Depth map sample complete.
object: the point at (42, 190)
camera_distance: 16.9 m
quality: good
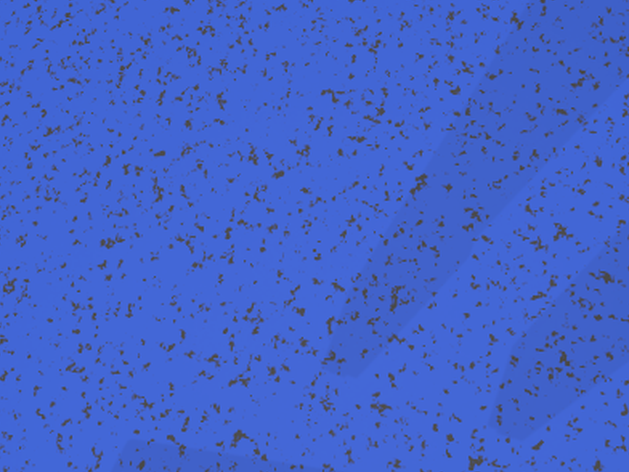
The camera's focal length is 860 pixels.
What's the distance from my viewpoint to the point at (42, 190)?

It looks closer to 16.9 centimetres, so I'd double-check that 16.9 m.

